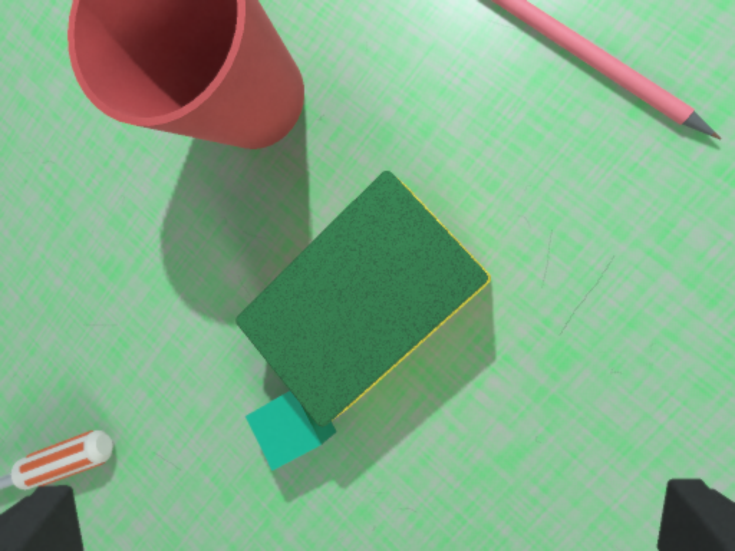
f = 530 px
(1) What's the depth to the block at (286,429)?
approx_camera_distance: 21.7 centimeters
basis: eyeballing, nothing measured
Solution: about 23.9 centimeters
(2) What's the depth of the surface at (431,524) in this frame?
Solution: about 24.2 centimeters
